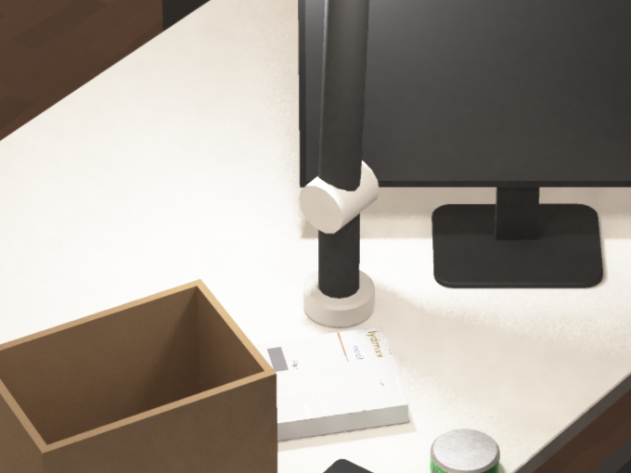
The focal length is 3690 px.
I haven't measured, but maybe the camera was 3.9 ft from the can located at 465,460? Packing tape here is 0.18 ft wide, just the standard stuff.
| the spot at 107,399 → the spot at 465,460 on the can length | 1.4 ft |
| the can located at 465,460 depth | 14.7 ft |
